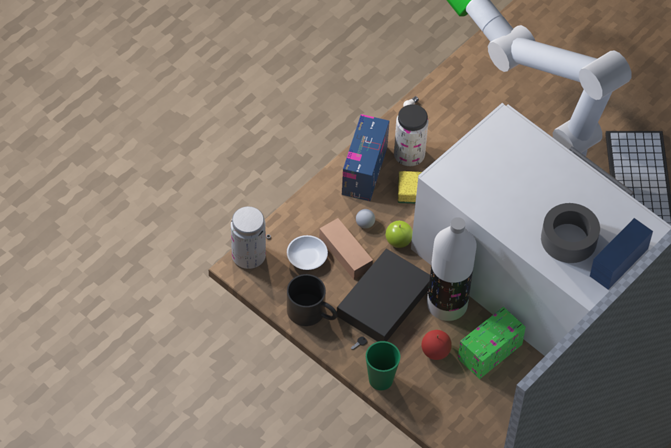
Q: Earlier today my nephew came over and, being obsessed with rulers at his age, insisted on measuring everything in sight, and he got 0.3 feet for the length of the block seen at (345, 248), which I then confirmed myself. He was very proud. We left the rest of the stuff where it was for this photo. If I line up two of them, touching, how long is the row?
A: Going by the figure you gave, it's 0.6 feet.
